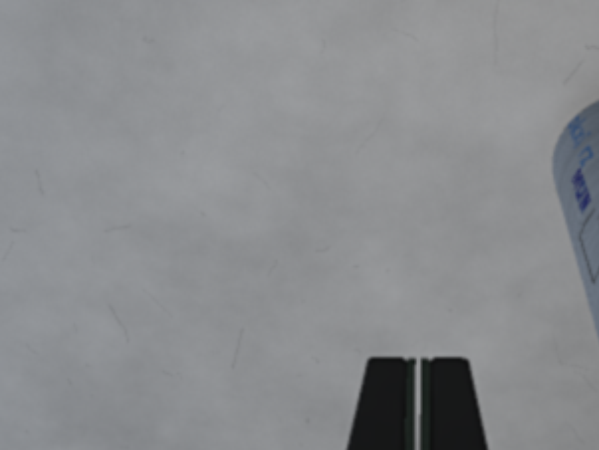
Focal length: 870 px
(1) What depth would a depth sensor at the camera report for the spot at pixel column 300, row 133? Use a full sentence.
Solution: The z-distance from the camera to the spot at pixel column 300, row 133 is 0.376 meters.
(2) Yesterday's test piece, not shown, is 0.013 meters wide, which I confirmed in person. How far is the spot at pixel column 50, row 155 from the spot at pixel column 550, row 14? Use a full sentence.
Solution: Measured point to point, the spot at pixel column 50, row 155 and the spot at pixel column 550, row 14 are 0.224 meters apart.
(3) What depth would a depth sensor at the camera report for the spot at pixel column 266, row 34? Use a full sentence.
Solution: The spot at pixel column 266, row 34 has a depth from the camera of 0.353 meters.
